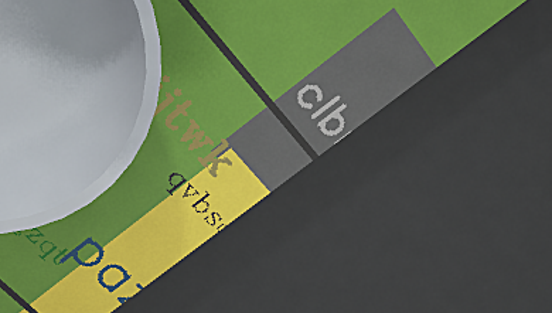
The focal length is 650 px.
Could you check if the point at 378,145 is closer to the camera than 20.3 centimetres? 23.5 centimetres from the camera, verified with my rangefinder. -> No
